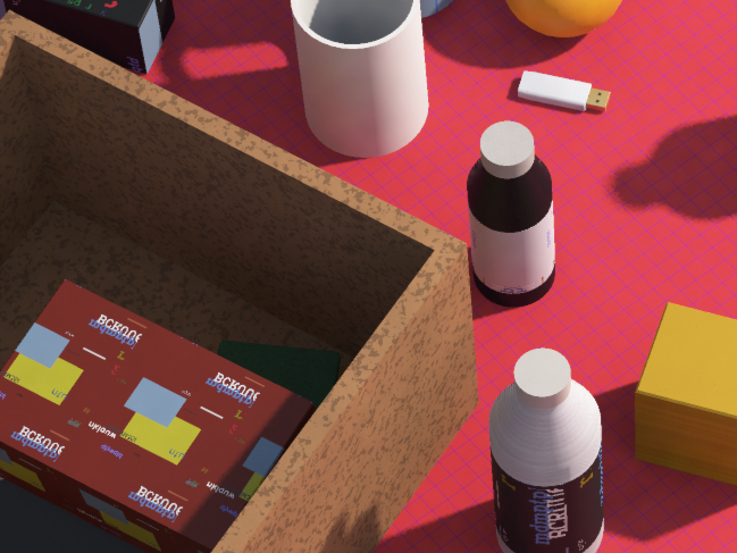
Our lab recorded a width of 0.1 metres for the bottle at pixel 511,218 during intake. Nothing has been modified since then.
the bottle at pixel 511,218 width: 0.1 metres
